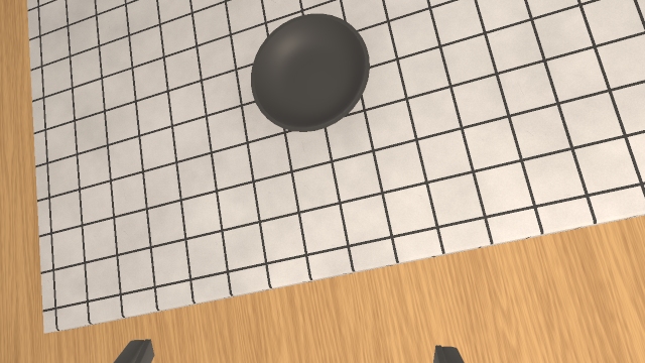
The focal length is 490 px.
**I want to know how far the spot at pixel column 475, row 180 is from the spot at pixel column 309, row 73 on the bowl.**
Roughly 14.9 cm

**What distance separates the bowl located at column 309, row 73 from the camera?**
Roughly 38.3 cm

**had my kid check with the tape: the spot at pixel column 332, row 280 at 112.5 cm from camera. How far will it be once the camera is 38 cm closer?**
74.5 cm

